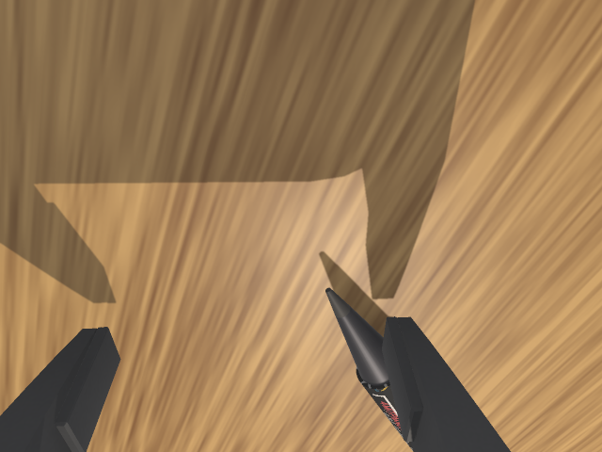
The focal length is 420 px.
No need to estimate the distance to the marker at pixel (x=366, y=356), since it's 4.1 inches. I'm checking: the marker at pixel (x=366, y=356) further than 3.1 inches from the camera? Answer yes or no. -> yes
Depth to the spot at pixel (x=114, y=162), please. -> The camera is 3.4 inches from the spot at pixel (x=114, y=162).
